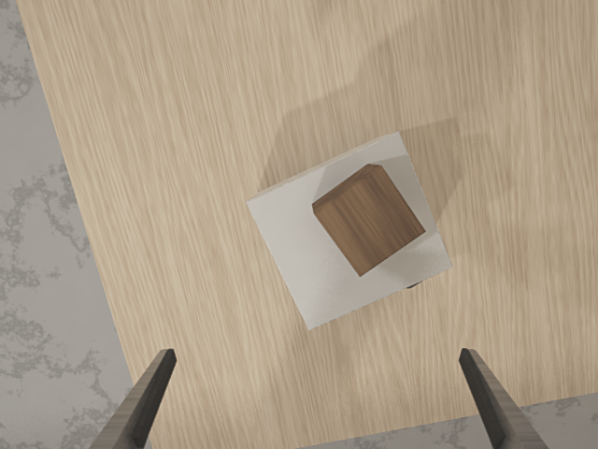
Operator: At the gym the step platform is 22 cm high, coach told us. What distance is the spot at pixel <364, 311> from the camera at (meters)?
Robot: 0.314
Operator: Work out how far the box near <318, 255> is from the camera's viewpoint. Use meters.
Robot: 0.243
